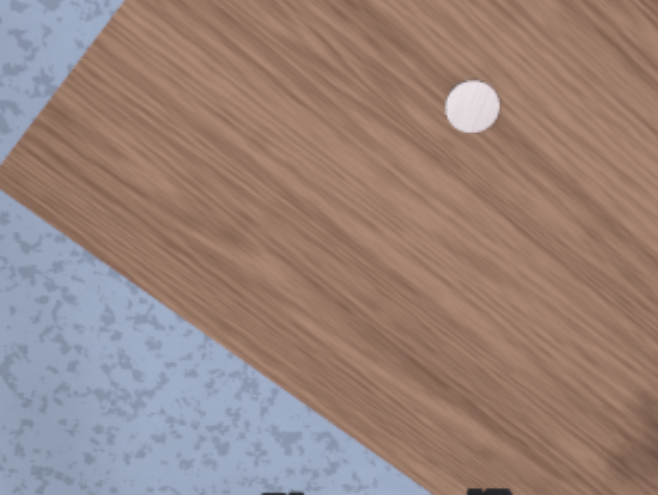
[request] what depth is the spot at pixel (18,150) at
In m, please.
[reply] 0.378
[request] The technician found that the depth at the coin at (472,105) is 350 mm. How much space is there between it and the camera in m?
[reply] 0.35
